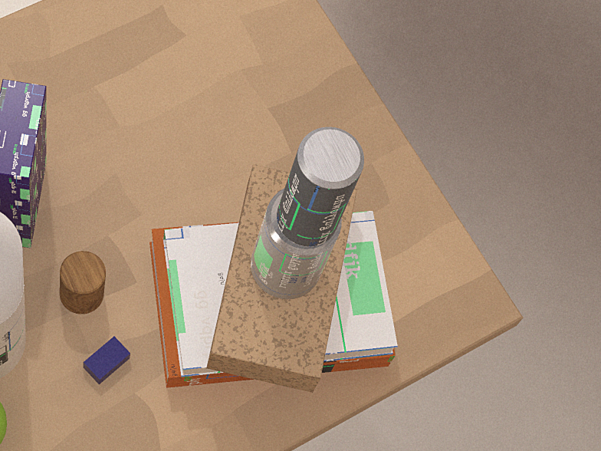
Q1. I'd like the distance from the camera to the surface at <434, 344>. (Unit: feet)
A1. 5 feet.

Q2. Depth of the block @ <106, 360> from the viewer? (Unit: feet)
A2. 5 feet.

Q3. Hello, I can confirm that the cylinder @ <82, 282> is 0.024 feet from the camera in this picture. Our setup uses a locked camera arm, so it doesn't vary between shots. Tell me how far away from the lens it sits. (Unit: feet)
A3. 0.024 feet can't be right. It looks like about 5 feet.

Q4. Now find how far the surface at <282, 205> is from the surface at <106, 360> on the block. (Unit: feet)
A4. 1 foot.

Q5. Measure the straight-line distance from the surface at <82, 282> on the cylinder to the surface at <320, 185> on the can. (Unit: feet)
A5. 1 foot.

